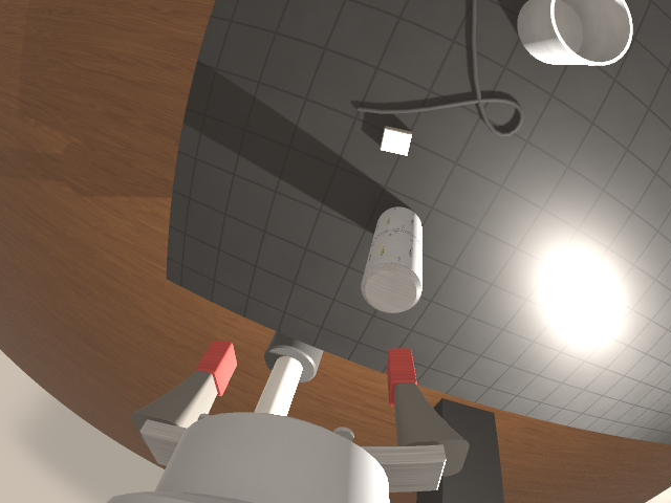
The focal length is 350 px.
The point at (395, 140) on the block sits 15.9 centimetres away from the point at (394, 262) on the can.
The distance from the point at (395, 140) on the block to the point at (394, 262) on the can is 15.9 centimetres.
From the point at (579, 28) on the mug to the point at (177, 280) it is 74.9 centimetres.
